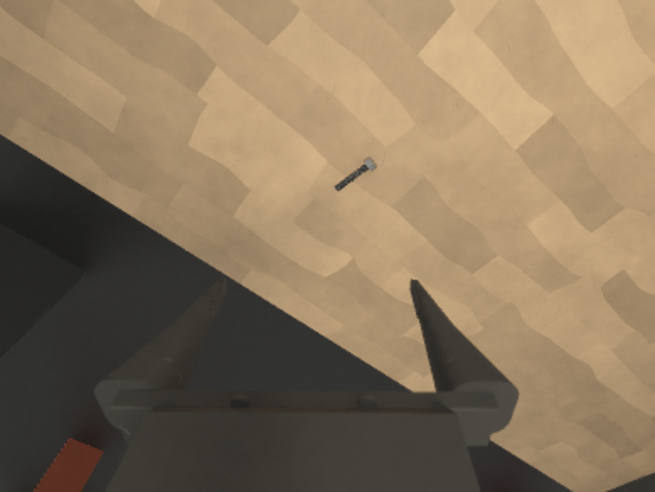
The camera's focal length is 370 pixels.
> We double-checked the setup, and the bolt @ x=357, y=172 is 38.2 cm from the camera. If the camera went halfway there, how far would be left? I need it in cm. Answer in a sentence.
It works out to 19.1 cm.
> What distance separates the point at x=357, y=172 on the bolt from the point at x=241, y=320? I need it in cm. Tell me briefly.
Straight line: 129.5 cm.
